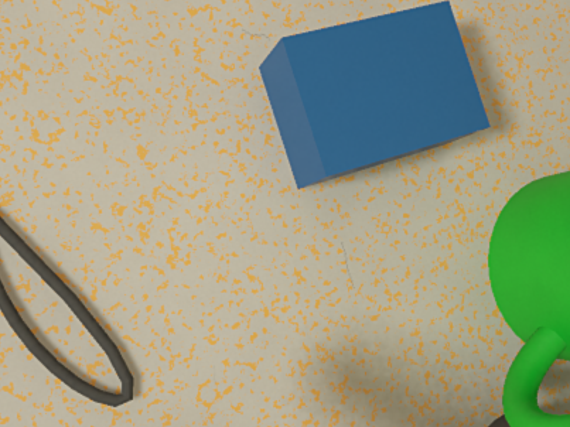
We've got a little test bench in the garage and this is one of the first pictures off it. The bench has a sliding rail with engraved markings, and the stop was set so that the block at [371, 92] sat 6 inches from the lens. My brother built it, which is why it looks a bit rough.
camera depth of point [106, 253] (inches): 6
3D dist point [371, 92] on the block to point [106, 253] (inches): 3
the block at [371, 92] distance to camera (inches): 6
